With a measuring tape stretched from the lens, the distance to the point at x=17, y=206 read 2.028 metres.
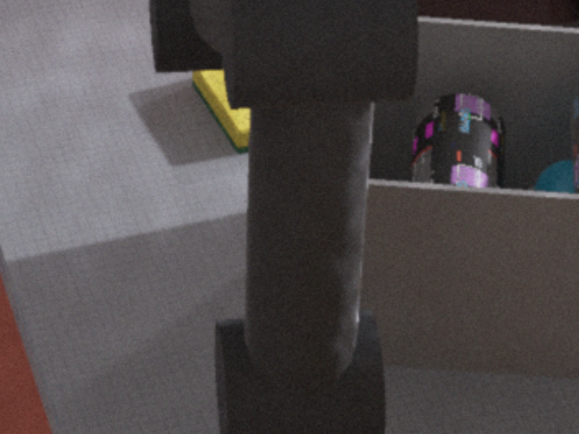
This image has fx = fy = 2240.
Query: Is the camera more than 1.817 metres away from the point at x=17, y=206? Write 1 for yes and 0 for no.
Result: 1
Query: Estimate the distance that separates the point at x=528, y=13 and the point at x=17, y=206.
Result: It comes to 0.576 metres.
